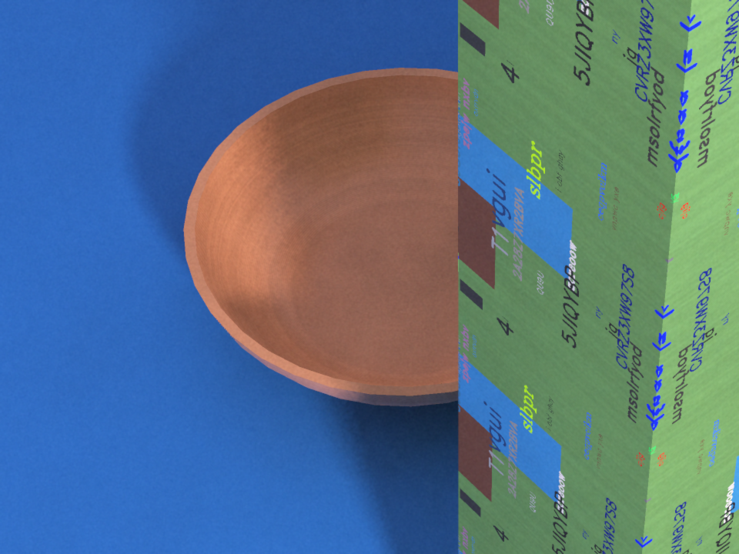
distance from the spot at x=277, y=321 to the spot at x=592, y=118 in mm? 286 mm
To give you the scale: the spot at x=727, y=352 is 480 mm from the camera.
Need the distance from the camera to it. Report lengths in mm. 480 mm
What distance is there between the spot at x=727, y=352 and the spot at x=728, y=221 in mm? 38 mm
